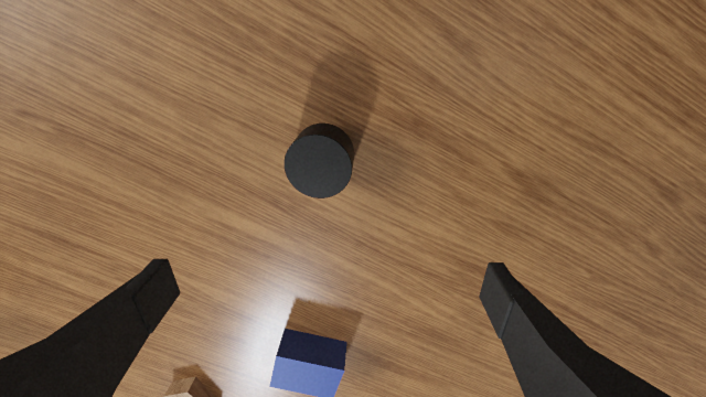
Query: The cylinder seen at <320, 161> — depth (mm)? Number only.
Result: 158
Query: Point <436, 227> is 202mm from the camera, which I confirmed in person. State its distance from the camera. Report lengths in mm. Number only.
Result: 202
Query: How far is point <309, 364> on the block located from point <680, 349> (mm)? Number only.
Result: 303
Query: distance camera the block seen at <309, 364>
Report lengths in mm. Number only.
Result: 238
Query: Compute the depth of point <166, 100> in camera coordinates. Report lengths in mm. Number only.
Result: 172
